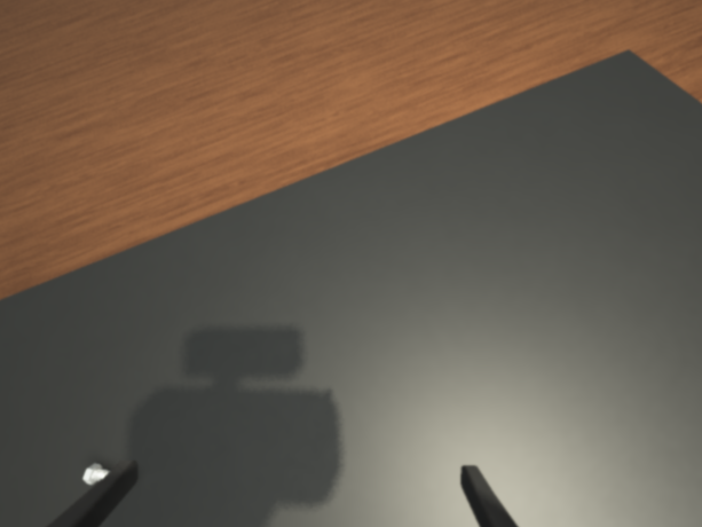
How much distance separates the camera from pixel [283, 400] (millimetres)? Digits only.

307

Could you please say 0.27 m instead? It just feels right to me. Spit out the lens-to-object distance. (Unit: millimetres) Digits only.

307

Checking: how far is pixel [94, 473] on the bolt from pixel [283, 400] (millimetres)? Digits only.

162

